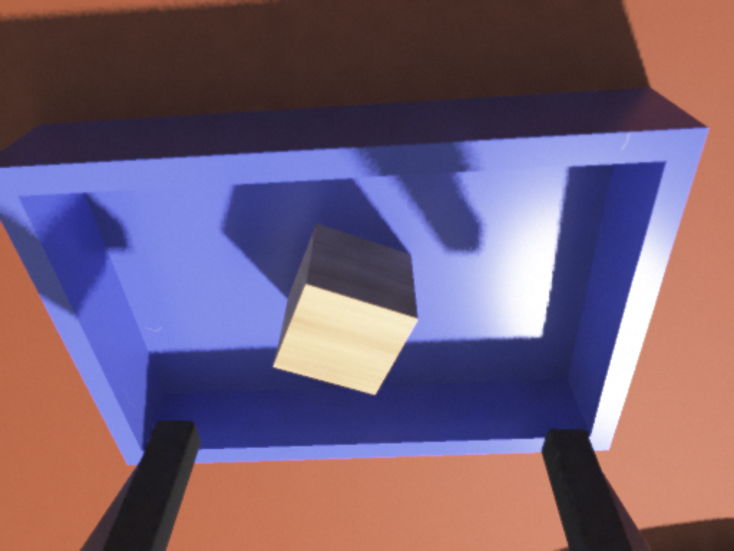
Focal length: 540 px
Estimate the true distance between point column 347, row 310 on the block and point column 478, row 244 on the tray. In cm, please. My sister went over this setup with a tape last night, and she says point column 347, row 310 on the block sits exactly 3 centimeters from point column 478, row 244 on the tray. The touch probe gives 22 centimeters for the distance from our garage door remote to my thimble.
3

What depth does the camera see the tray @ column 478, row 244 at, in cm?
9.9

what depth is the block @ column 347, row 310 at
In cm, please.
8.5

